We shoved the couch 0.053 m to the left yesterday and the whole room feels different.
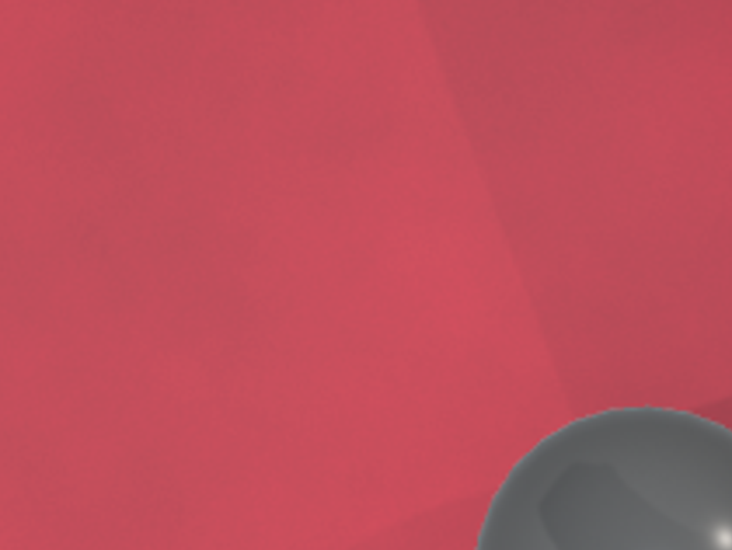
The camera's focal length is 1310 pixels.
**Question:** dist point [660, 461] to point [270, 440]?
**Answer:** 0.07 m

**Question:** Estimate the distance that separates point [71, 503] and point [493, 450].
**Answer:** 0.069 m

